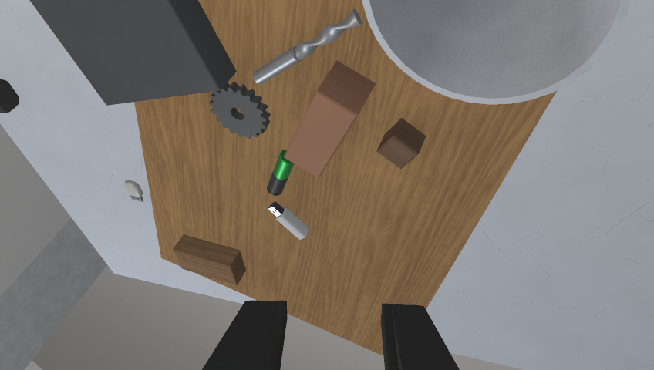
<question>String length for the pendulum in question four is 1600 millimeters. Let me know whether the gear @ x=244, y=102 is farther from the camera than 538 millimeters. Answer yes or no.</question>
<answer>No</answer>
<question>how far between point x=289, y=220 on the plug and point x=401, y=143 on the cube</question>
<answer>Approx. 172 millimeters</answer>
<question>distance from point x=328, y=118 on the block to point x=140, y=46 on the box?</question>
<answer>Approx. 152 millimeters</answer>
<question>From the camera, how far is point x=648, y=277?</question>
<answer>Approx. 413 millimeters</answer>
